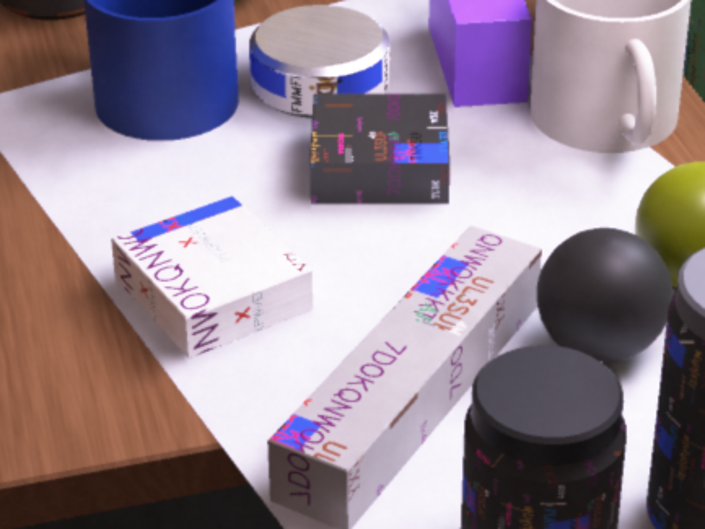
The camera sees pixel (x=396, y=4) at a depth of 122.1 cm.
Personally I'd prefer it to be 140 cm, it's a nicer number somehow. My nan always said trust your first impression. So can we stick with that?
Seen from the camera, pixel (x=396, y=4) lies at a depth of 122.1 cm.
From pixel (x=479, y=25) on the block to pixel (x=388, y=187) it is 12.7 cm.
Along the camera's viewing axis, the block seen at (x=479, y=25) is 108.3 cm out.
